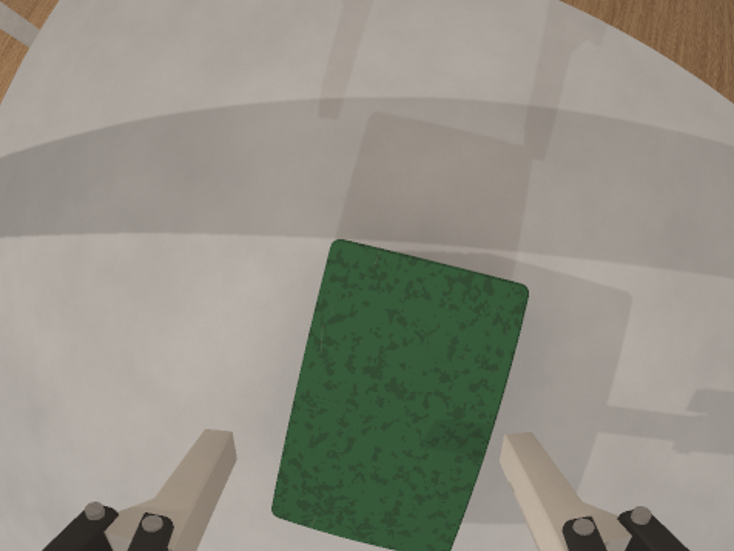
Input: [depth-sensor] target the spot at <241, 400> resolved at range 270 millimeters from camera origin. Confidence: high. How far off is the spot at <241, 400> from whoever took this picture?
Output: The camera sees the spot at <241, 400> at a depth of 270 millimeters.
